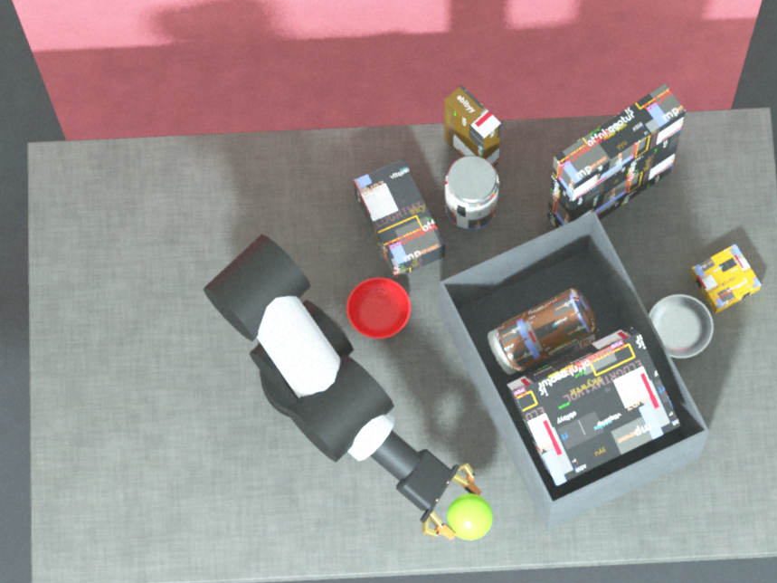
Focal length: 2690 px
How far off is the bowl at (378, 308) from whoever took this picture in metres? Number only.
4.2
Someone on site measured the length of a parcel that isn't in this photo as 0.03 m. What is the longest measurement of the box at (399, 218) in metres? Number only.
0.17
